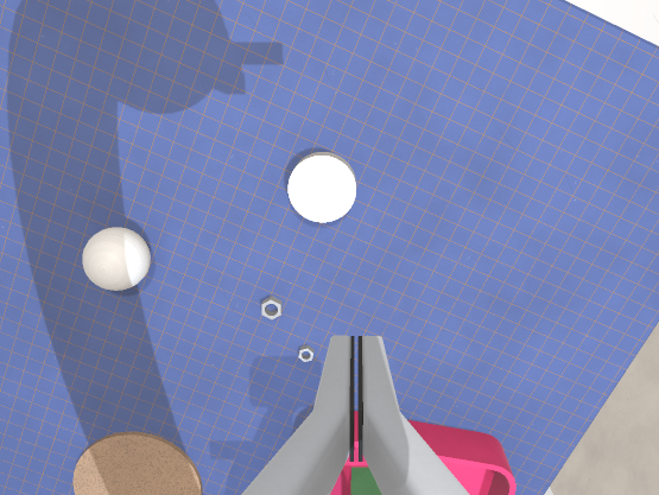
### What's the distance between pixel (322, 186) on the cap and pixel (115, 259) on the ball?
about 13.1cm

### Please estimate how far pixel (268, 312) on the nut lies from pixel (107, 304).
about 11.1cm

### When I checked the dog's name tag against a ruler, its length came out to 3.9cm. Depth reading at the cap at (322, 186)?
about 35.2cm

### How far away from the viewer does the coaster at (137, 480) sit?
about 44cm

